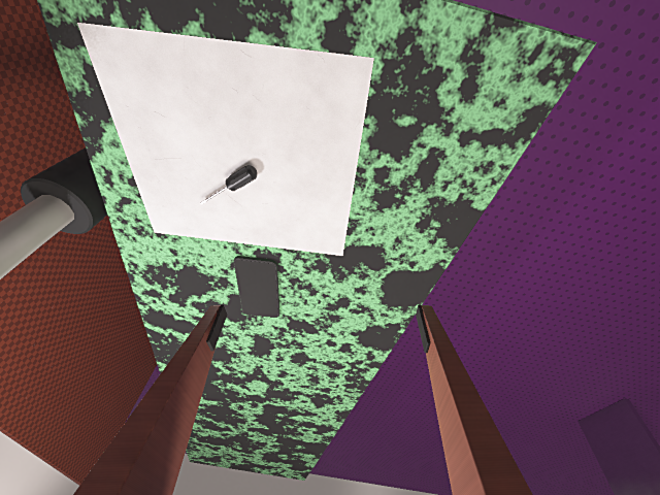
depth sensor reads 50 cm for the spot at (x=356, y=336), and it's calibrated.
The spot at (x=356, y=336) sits 50 cm from the camera.
